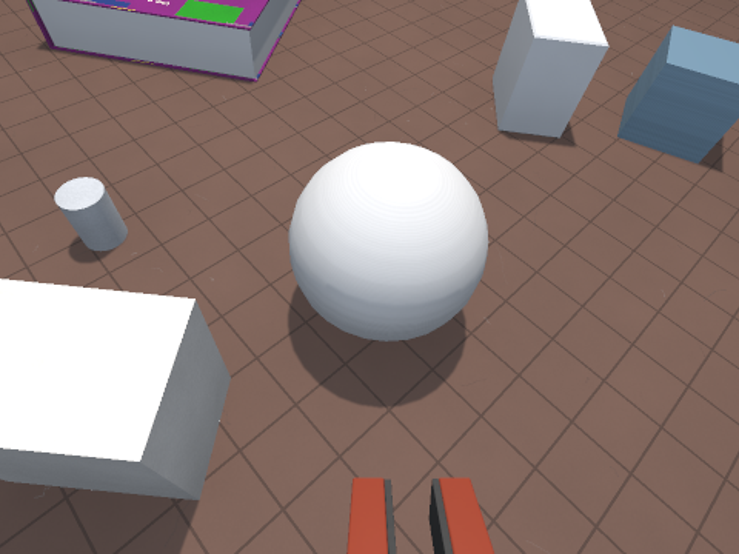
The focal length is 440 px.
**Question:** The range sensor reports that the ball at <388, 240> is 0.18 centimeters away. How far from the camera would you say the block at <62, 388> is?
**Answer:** approx. 9.5 centimeters

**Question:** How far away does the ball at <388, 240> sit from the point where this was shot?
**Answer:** I think there's been a mix-up: it looks like 11.8 centimeters, not 0.18 centimeters.

